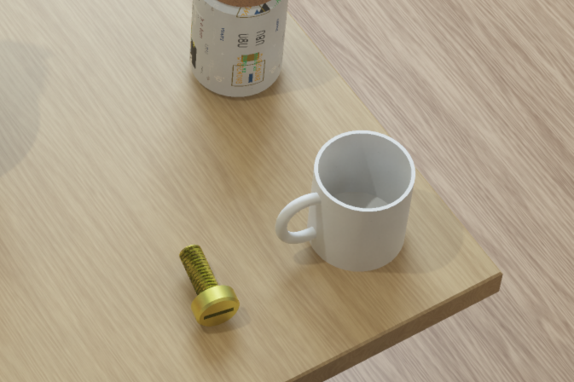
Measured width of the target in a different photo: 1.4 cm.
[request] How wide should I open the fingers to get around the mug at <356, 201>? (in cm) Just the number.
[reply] 9
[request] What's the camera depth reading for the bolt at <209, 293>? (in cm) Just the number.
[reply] 210
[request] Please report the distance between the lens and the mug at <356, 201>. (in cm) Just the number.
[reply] 220
